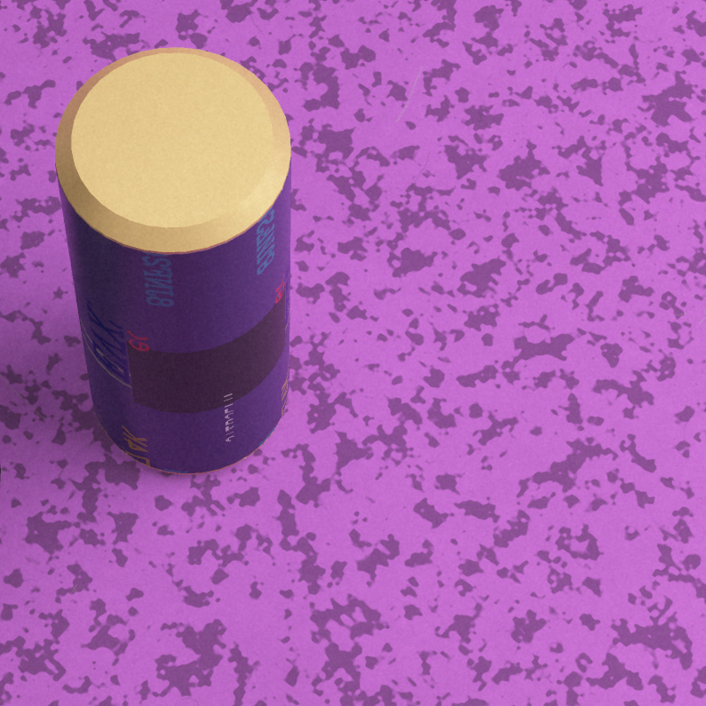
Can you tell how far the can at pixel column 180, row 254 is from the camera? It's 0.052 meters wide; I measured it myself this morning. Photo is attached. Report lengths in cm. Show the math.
Real span = 5.2 cm (from the question)
Edge pixels: (70, 260), (289, 260)
Apparent span = 289 - 70 = 219 px
Focal length ~ 2580 px
Depth = focal length * real span / apparent span = 2580 * 5.2 / 219 = 61.3 cm
